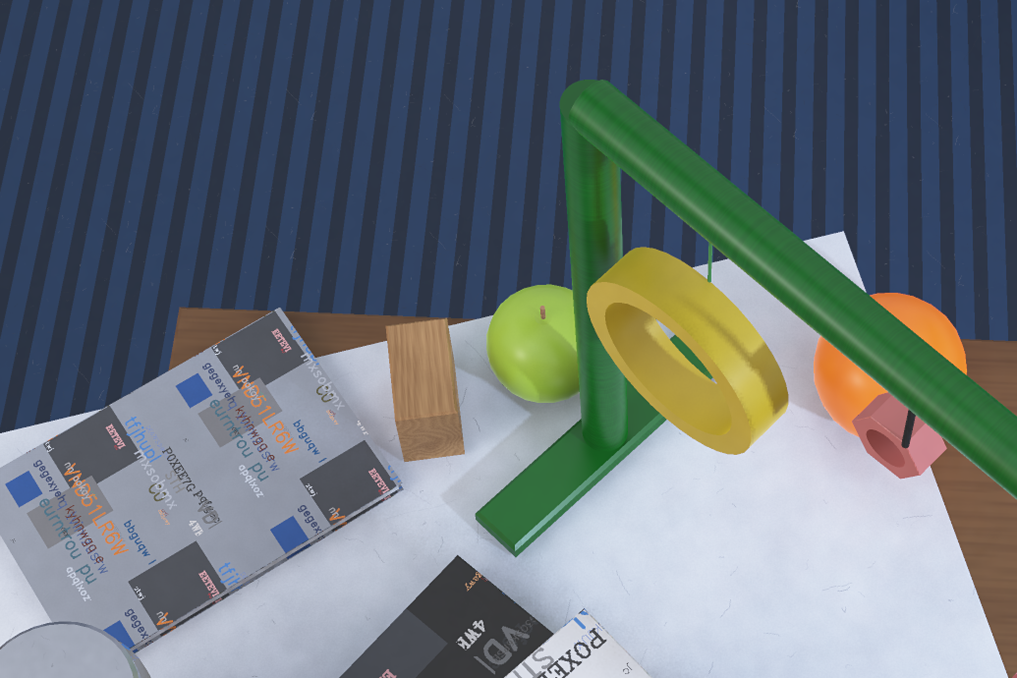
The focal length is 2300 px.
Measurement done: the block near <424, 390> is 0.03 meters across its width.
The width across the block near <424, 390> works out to 0.03 meters.
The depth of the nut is 0.85 meters.
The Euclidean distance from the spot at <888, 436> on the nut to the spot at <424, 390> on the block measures 0.29 meters.
